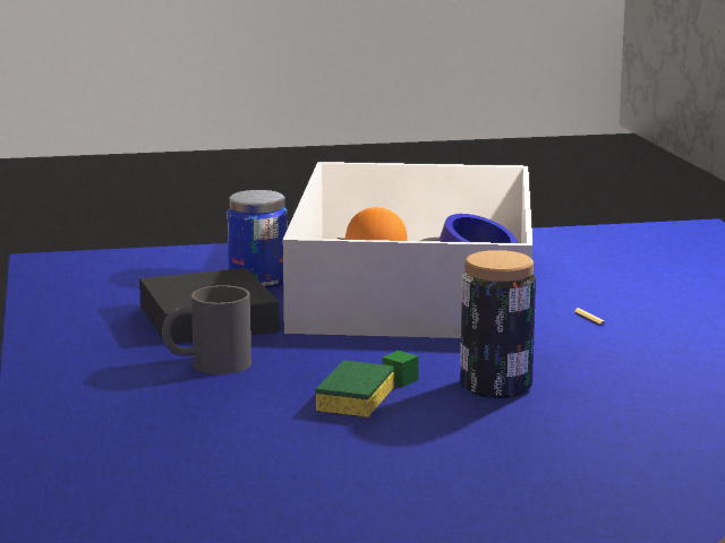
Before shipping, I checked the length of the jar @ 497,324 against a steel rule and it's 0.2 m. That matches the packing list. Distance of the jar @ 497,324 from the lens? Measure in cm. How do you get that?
True span ≈ 20.0 cm, as given
Edges: (496, 397), (499, 250)
Span in the image = √((499 - 496)² + (397 - 250)²) = 147 px
Focal length ≈ 1670 px
Depth = focal length · true span / span in the image = 1670 · 20.0 / 147 = 227.2 cm
